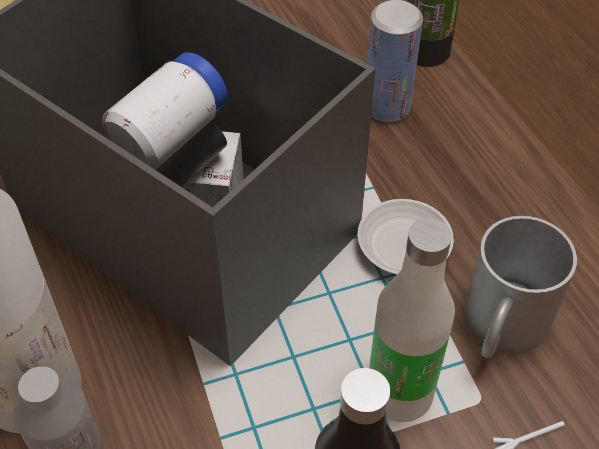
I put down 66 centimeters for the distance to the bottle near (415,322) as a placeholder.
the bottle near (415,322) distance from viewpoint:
68 centimeters
